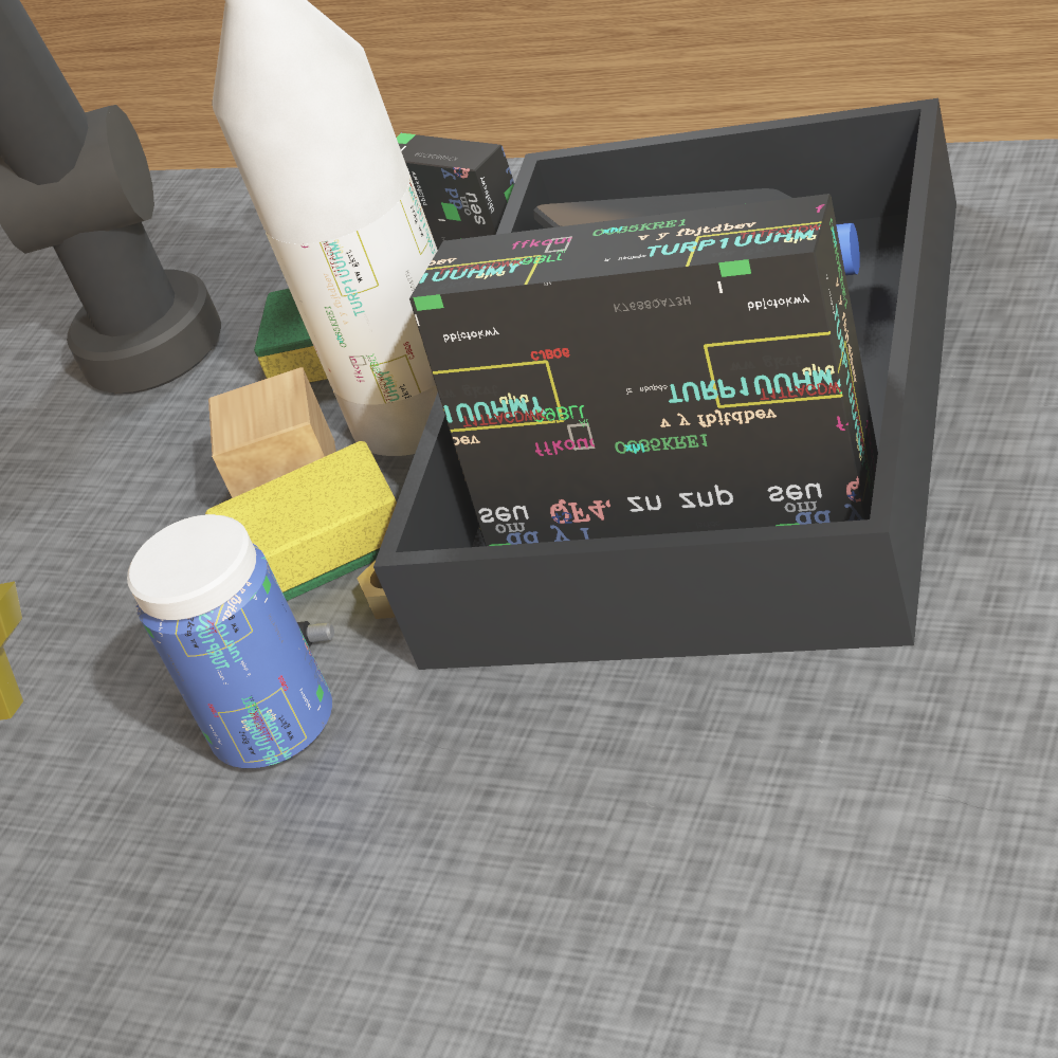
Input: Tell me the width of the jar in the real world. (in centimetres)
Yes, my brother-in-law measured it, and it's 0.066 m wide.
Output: 6.6 cm
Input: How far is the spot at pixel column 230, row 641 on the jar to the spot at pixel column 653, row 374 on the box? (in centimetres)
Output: ~24.8 cm
